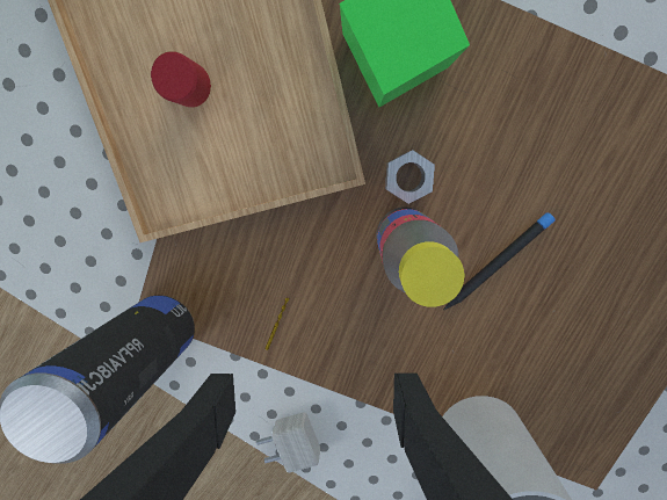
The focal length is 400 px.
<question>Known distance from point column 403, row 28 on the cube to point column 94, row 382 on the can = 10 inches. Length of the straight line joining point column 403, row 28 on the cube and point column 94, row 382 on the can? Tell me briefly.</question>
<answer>Straight line: 10 inches.</answer>
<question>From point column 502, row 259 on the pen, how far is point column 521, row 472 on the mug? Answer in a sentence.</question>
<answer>I get 5.6 inches.</answer>
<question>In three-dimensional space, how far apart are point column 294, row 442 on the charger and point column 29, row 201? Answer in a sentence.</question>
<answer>It comes to 11.1 inches.</answer>
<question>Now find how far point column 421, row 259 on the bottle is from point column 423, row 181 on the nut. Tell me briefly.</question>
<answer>4.3 inches</answer>
